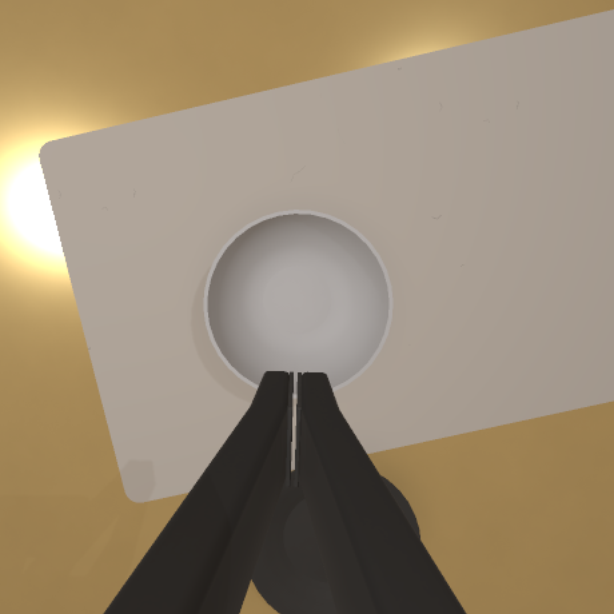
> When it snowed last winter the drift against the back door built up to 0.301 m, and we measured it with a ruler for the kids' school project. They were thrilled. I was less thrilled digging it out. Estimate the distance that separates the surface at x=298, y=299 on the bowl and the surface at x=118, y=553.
0.278 m
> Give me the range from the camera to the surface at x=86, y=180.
0.382 m
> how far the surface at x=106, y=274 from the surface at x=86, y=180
0.08 m
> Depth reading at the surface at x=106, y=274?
0.391 m
